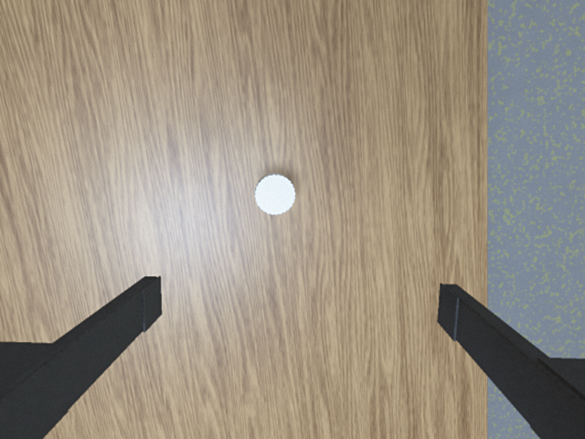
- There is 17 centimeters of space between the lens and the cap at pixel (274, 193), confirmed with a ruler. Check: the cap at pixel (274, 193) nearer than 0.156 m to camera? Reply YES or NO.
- NO
